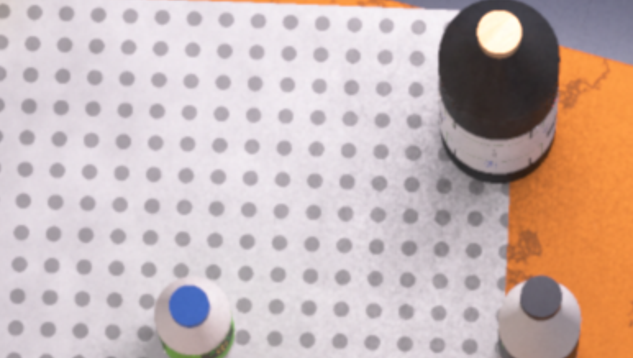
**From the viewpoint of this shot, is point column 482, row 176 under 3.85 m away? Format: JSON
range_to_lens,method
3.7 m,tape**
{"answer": true}

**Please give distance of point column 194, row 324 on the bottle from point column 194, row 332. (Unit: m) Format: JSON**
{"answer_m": 0.02}

